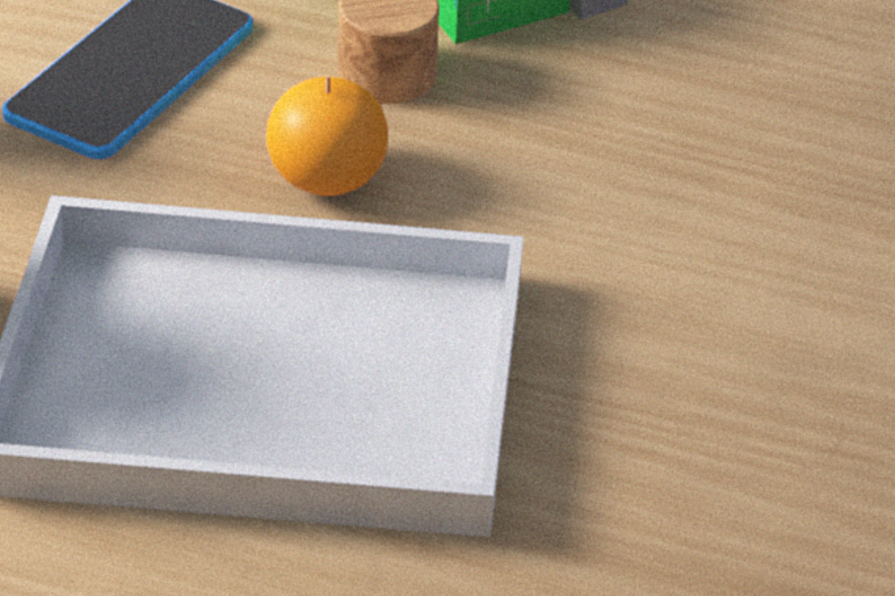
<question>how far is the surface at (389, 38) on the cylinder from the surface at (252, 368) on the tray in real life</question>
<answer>Around 215 millimetres.</answer>
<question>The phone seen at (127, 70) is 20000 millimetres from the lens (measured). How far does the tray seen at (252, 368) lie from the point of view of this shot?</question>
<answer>Around 1166 millimetres.</answer>
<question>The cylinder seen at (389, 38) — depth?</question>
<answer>Around 1308 millimetres.</answer>
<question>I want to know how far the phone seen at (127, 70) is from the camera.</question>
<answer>Roughly 1326 millimetres. The 20000 millimetres figure must have the wrong number or unit.</answer>
